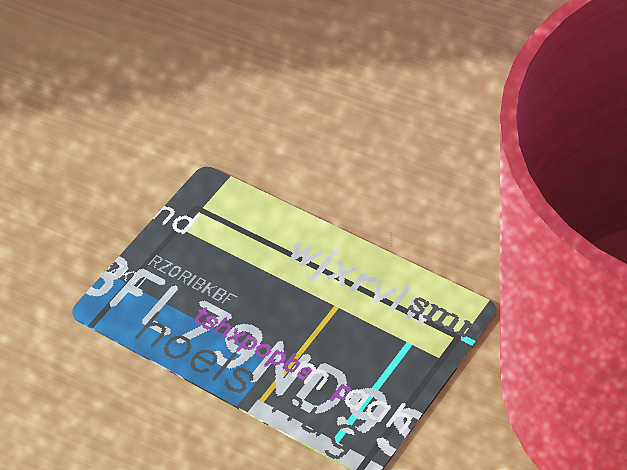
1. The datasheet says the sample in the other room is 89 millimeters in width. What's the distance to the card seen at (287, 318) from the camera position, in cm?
39.7cm
